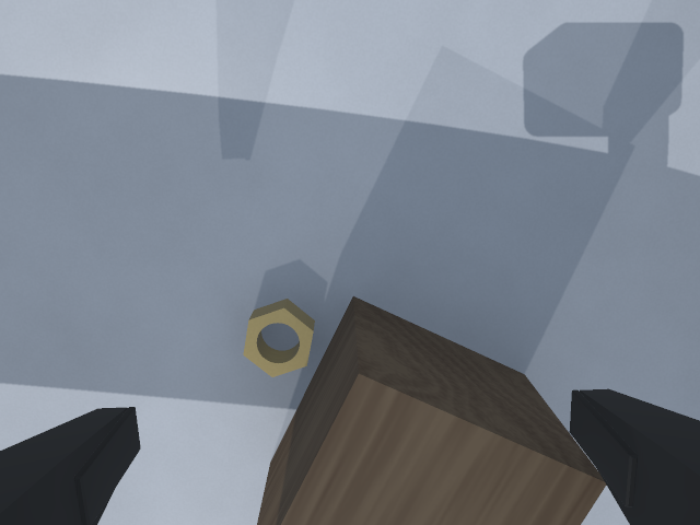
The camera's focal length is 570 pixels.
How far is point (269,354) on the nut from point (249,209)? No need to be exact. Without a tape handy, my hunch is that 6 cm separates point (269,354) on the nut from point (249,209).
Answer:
4 cm or so.
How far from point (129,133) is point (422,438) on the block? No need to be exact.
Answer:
That's roughly 12 cm.
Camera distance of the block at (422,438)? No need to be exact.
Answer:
Depth: 12 cm.
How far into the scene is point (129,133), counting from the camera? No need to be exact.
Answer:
Roughly 16 cm.
